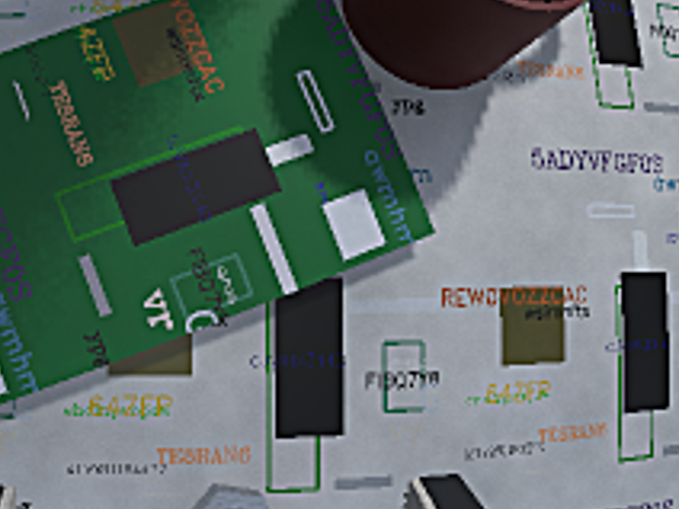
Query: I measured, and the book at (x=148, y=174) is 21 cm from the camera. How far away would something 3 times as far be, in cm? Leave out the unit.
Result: 63
